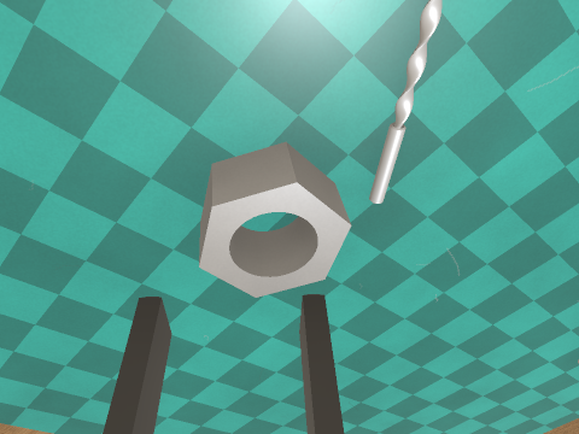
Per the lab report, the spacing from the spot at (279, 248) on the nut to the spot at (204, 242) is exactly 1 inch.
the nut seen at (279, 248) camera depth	5 inches
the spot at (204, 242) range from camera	4 inches
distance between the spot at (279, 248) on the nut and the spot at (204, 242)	1 inch
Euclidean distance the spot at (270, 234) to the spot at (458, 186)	2 inches
